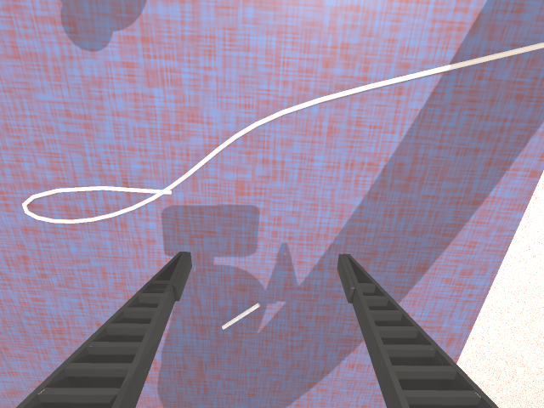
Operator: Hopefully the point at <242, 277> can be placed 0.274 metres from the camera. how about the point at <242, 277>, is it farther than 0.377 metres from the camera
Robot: no
